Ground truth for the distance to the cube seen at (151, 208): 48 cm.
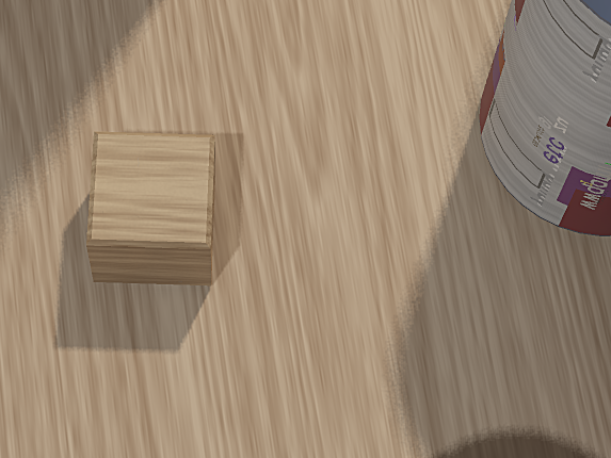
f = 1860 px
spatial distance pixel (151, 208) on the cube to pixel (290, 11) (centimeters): 9
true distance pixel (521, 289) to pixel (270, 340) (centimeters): 7
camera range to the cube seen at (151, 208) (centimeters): 48
